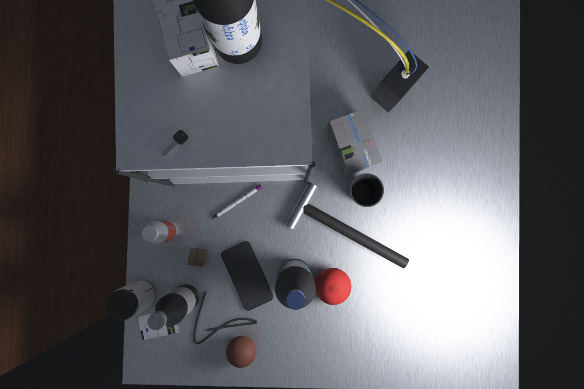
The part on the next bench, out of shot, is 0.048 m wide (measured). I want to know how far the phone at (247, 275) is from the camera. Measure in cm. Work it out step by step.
True size ≈ 7.1 cm
Edges: (232, 282), (261, 269)
Size in pixels = √((261 − 232)² + (282 − 269)²) = 32 px
Focal length ≈ 460 px
Distance = focal length × true size / size in pixels = 460 × 7.1 / 32 = 102.1 cm
